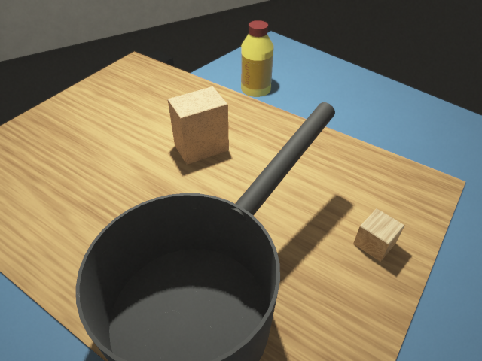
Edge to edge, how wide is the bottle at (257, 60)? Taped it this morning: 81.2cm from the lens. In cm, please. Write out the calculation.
Distance = 81.2 cm (given)
Edges: (241, 57), (272, 59)
Span in the image = sqrt((272 - 241)^2 + (59 - 57)^2) = 31 px
Focal length ≈ 390 px
Real span = distance * span in the image / focal length = 81.2 * 31 / 390 = 6.5 cm
